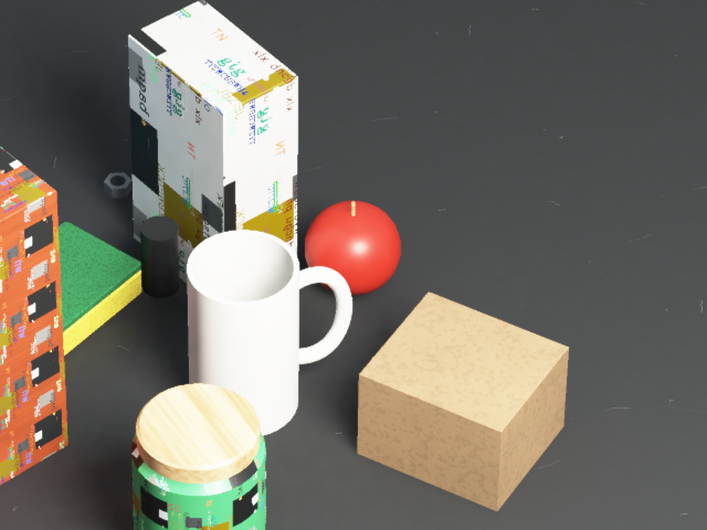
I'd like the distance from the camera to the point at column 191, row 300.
about 2.6 m
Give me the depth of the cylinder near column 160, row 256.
about 2.72 m
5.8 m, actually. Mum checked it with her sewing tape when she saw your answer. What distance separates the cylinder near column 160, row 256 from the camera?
5.8 m
